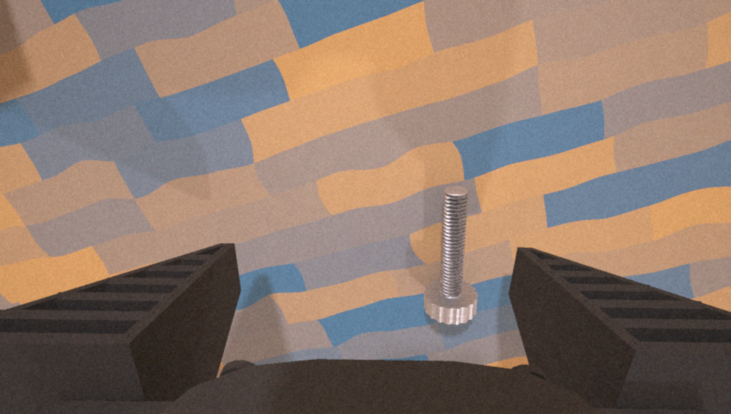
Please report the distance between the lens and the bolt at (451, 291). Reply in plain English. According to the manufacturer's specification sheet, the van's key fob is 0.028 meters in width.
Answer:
I'd say 0.117 meters.
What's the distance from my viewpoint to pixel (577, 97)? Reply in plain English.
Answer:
Roughly 0.104 meters.
